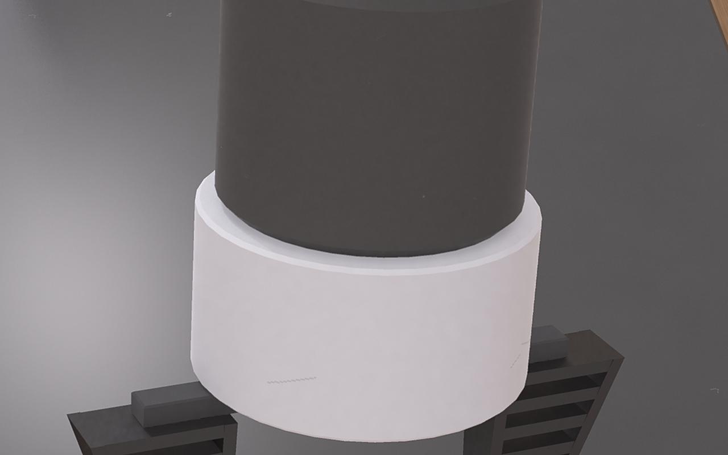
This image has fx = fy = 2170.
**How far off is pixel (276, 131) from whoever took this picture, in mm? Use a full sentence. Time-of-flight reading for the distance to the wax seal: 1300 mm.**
The camera sees pixel (276, 131) at a depth of 487 mm.

